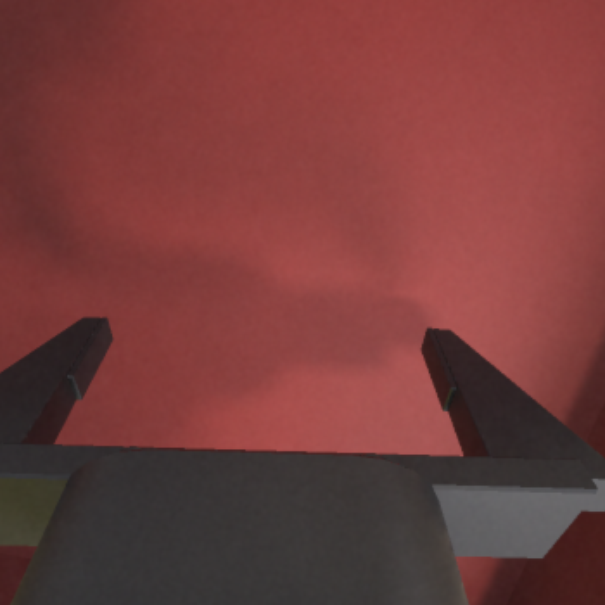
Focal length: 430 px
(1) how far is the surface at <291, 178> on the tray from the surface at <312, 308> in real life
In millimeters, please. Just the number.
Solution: 36
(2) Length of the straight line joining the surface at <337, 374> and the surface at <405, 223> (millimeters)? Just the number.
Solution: 47
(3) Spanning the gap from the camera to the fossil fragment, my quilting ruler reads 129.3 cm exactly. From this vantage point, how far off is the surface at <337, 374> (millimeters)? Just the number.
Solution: 128
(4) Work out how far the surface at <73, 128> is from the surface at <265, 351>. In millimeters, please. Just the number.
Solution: 77
